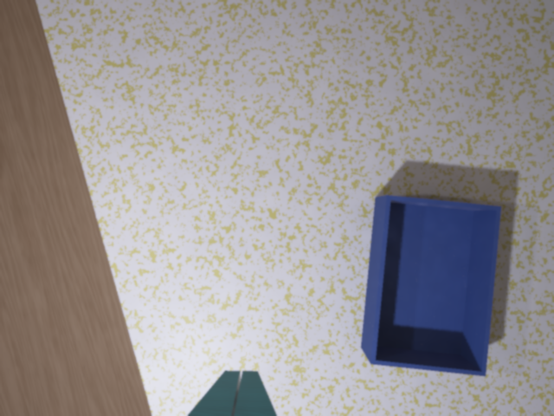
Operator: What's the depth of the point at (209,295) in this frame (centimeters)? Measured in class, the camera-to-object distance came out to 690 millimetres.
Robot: 69 centimeters
